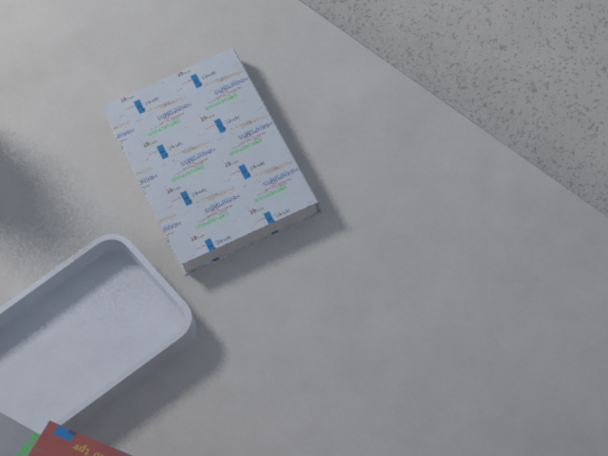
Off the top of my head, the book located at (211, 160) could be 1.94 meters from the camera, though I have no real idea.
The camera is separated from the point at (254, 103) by 1.93 meters.
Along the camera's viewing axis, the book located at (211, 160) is 1.91 meters out.
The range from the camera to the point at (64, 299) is 1.88 meters.
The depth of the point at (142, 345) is 1.84 meters.
